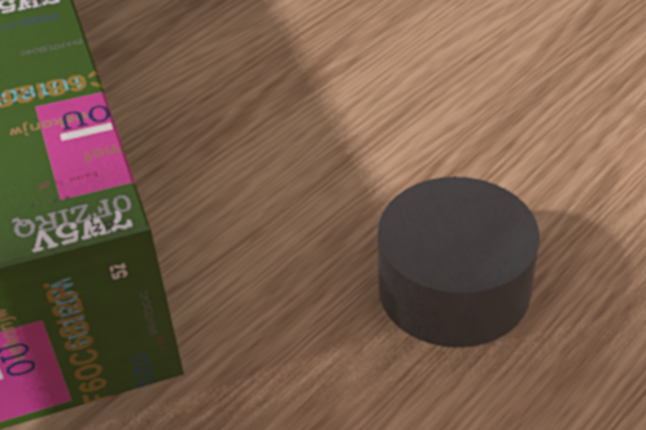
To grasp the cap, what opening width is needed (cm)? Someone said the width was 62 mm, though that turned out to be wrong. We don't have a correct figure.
4.2 cm.
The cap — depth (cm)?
28.8 cm.
